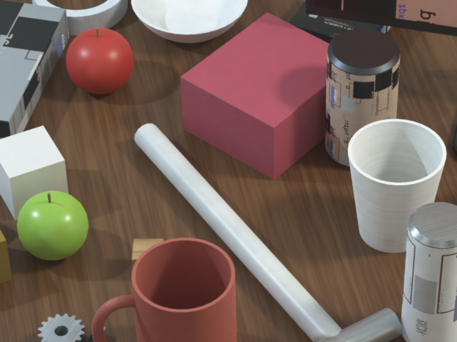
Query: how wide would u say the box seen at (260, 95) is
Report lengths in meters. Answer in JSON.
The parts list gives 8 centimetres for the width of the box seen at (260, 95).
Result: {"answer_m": 0.08}
